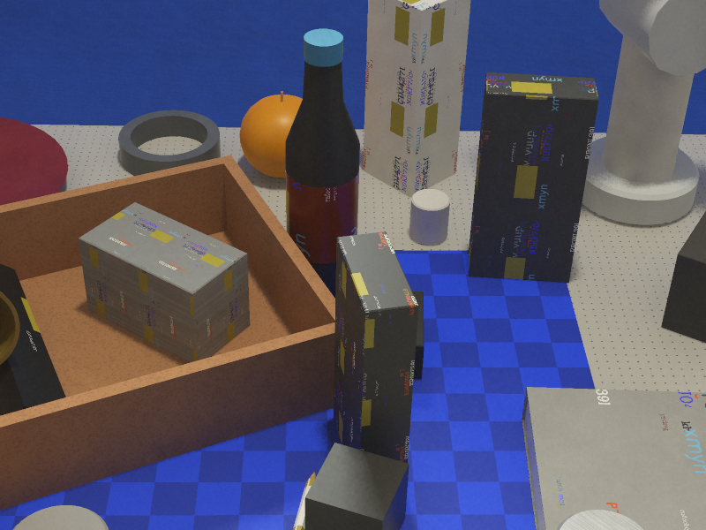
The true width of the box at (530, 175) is 8.8 centimeters.
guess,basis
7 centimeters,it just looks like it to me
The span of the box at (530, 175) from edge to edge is 8.8 centimeters.
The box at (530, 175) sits 99.2 centimeters from the camera.
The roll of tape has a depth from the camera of 123.3 centimeters.
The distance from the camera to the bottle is 94.3 centimeters.
